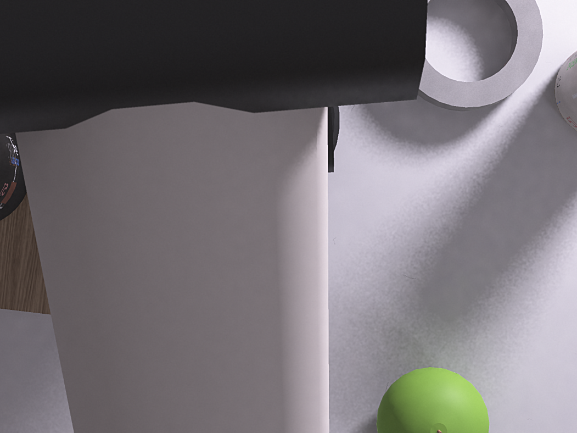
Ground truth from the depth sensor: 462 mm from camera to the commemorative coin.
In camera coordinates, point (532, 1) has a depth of 889 mm.
